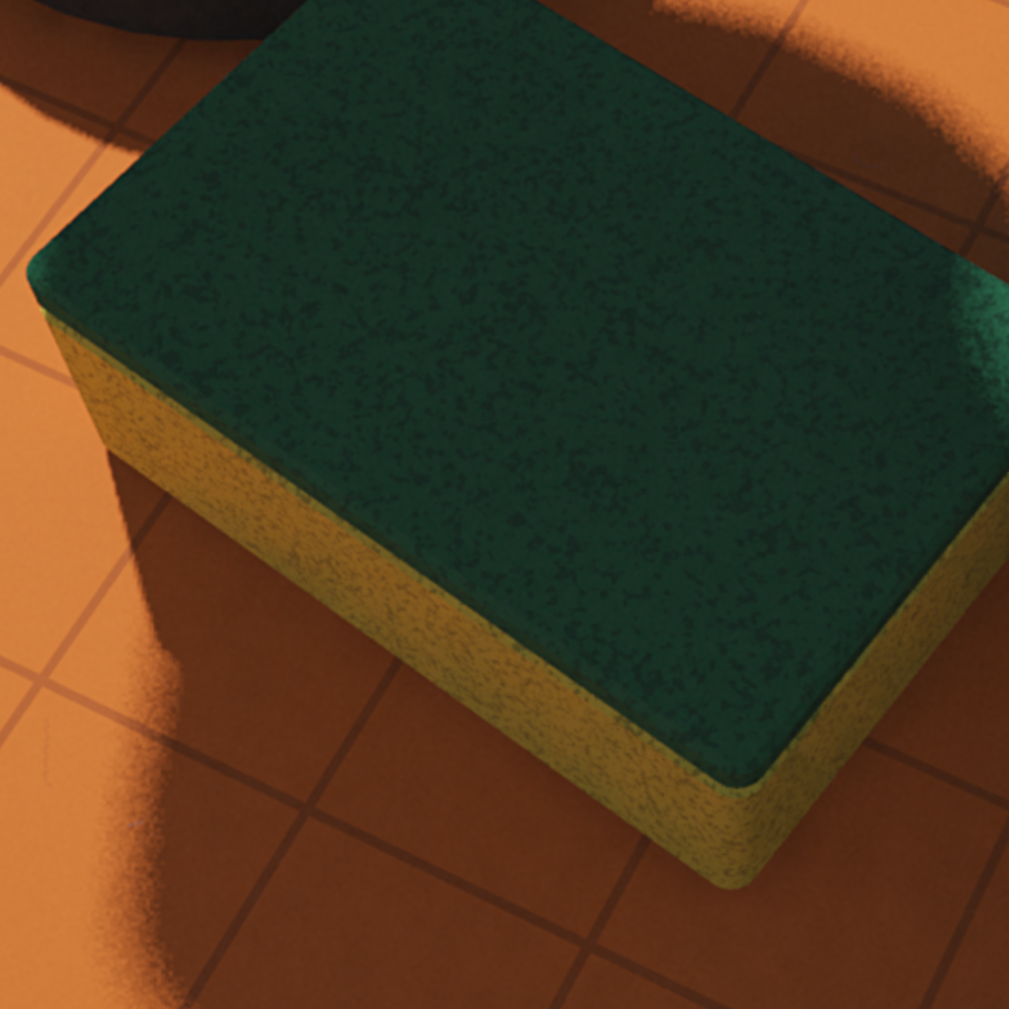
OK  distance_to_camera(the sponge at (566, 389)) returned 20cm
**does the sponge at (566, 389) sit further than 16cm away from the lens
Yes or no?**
Yes.

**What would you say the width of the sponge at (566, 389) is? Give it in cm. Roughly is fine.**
6cm.

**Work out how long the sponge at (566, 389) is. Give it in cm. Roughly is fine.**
9cm.

